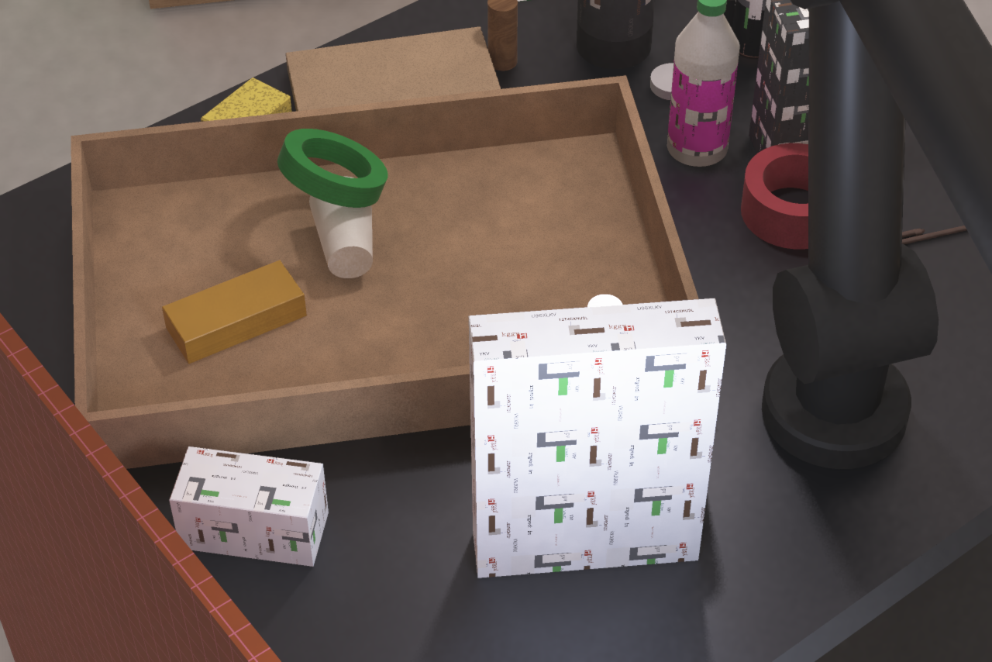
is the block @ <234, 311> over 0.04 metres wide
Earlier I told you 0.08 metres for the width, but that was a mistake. yes
